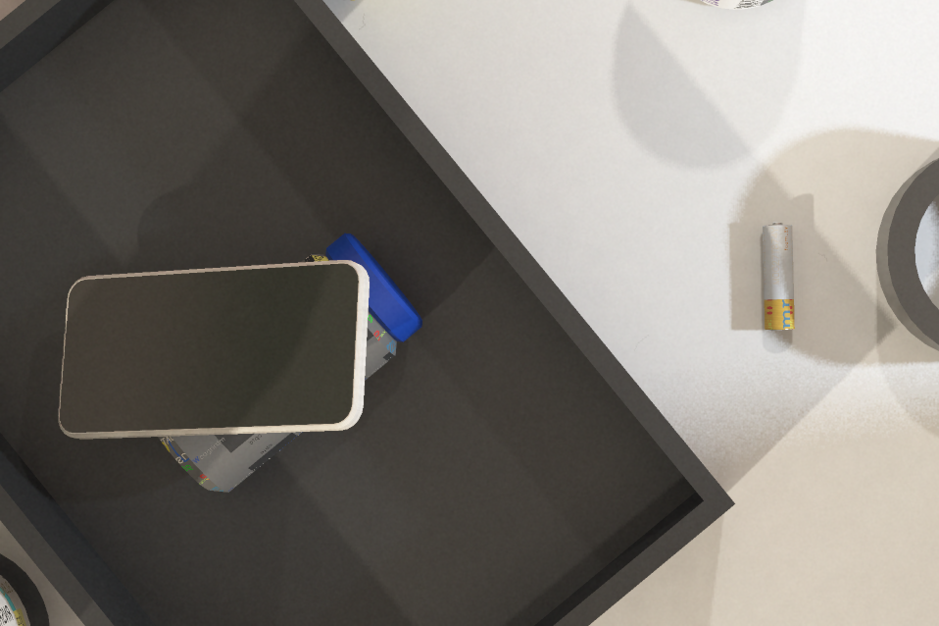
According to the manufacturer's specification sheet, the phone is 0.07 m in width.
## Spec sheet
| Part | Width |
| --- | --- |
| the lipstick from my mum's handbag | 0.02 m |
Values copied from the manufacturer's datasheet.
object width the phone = 0.07 m
